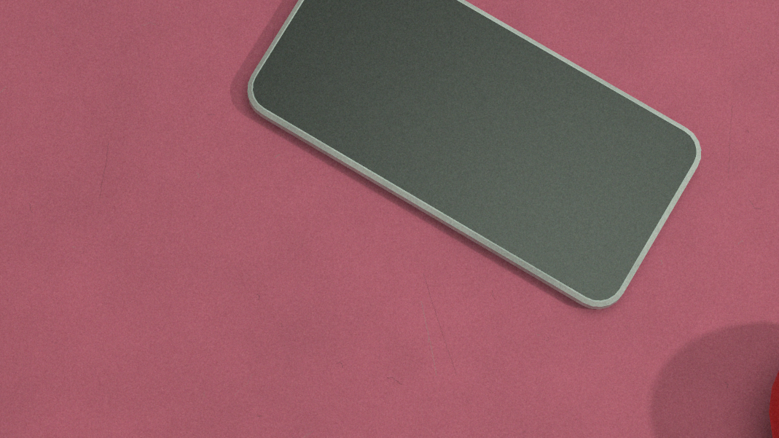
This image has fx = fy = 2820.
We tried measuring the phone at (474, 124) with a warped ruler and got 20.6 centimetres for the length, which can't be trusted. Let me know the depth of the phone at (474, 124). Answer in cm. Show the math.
Physical size ≈ 15.3 cm
Edges: (290, 14), (659, 231)
Size in pixels = √((659 − 290)² + (231 − 14)²) = 428 px
Depth = focal length × physical size / size in pixels = 2820 × 15.3 / 428 = 100.8 cm
